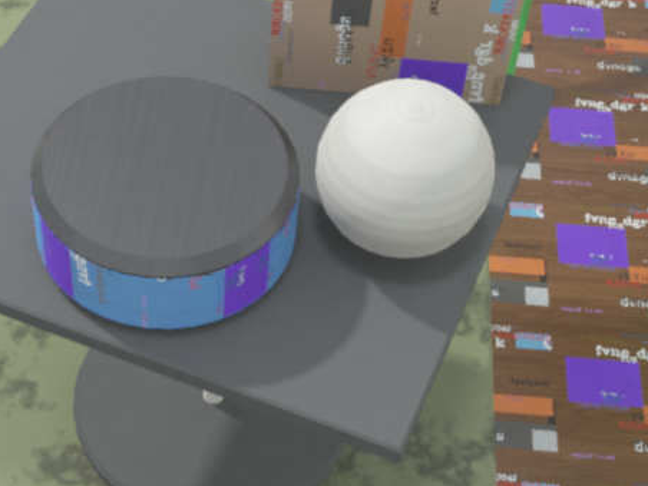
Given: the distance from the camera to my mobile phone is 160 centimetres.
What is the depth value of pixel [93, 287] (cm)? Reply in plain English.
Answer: 45.1 centimetres.
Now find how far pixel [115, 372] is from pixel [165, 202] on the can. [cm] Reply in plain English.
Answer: Just about 19.2 centimetres.
